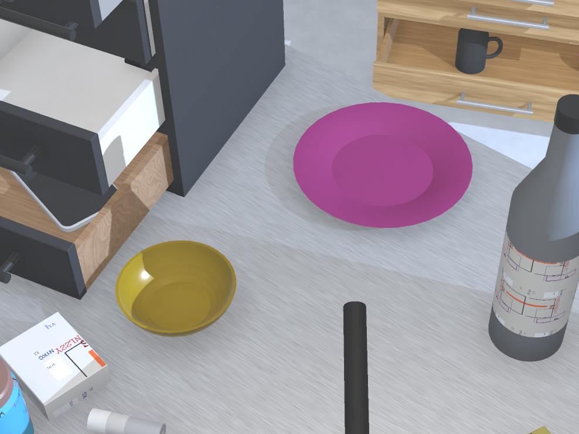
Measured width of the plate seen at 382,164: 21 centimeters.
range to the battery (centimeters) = 108
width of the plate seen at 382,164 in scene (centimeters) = 21
